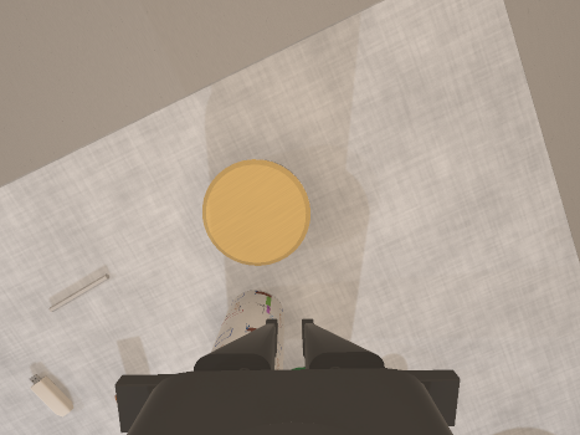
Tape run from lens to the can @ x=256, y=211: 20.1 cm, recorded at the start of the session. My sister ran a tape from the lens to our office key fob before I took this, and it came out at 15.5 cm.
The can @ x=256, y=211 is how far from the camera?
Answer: 20.1 cm
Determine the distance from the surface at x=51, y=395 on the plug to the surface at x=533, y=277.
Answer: 40.7 cm
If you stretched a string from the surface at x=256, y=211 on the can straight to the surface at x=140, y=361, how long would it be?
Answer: 16.9 cm
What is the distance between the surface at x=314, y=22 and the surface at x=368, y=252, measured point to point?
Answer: 93 cm
